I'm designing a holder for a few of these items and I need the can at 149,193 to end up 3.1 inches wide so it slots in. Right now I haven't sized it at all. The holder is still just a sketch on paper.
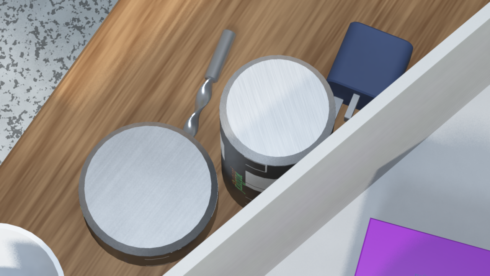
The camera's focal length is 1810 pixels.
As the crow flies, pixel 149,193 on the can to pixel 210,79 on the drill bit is 3.7 inches.
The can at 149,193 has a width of 3.3 inches.
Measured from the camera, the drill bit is 45 inches away.
